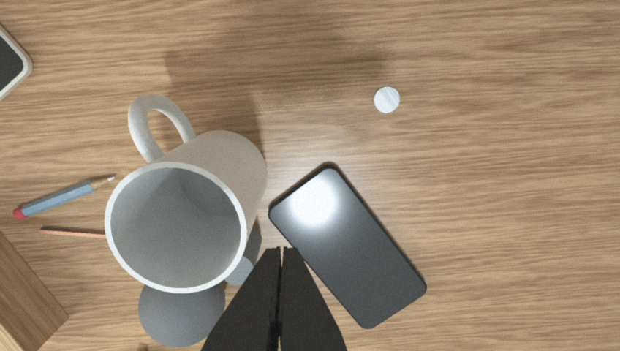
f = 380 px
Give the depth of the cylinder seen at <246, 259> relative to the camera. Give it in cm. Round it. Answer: 27 centimetres
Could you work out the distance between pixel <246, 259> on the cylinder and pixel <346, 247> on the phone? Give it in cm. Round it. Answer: 9 centimetres
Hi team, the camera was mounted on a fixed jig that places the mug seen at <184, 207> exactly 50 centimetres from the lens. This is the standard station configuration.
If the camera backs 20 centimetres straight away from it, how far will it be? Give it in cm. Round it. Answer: 70 centimetres
